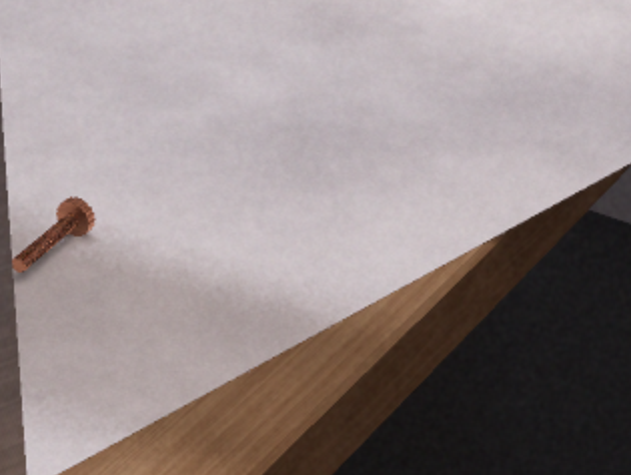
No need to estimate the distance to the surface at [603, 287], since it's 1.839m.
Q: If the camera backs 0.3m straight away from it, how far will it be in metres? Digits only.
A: 2.139
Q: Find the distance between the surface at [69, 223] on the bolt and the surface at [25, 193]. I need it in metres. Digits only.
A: 0.03
